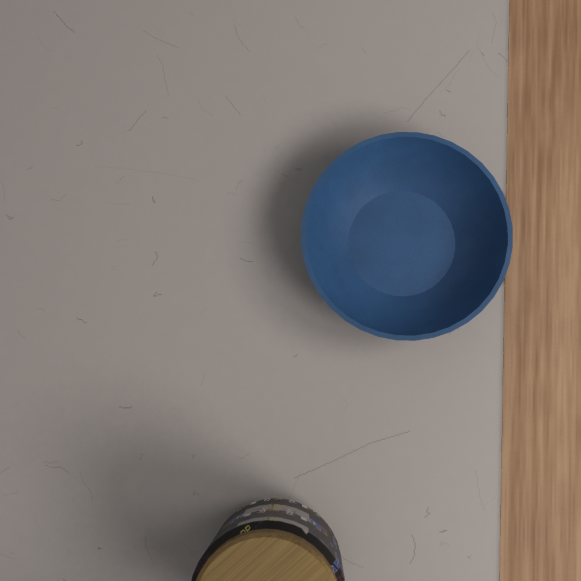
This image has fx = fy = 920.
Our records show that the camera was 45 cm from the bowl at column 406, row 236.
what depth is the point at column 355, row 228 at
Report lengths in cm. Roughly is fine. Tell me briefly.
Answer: The depth is 45 cm.
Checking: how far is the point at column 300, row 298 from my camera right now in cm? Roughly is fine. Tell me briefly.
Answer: 45 cm.
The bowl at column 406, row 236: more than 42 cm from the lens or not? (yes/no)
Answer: Yes
